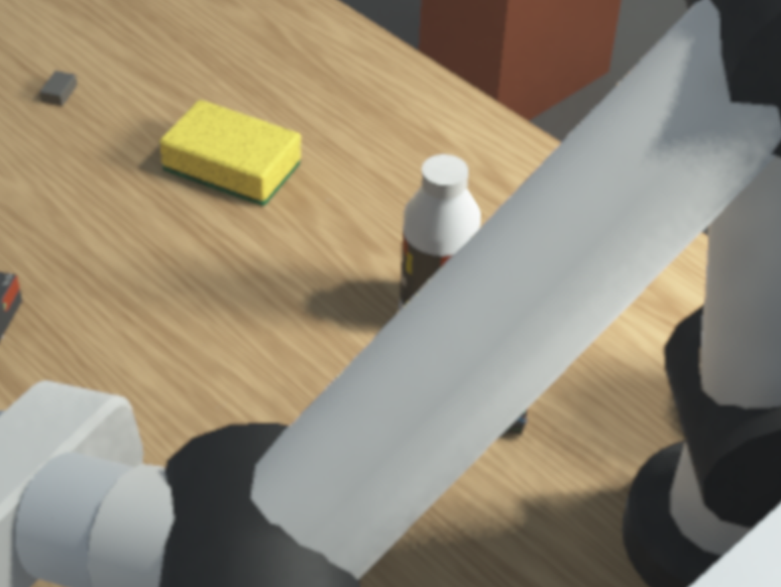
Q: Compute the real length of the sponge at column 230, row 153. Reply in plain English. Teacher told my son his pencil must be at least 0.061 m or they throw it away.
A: Along its longest axis, the sponge at column 230, row 153 measures 0.102 m.
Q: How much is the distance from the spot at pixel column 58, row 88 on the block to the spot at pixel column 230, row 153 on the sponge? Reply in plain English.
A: Between the spot at pixel column 58, row 88 on the block and the spot at pixel column 230, row 153 on the sponge, the distance is 0.185 m.
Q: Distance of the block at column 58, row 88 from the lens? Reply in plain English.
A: The scene depth at the block at column 58, row 88 is 1.189 m.
